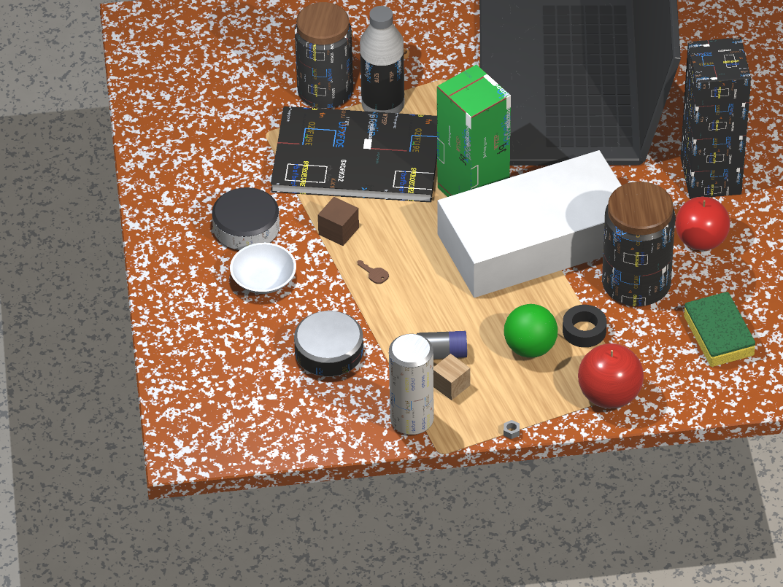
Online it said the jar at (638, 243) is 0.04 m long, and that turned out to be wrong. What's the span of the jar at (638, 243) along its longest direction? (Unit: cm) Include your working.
Distance from the camera ≈ 460.3 cm
Endpoints: (636, 306), (641, 182)
Span in the image = √((641 - 636)² + (306 - 182)²) = 124 px
Focal length ≈ 3710 px
True span = distance from the camera × span in the image / focal length = 460.3 × 124 / 3710 = 15.4 cm
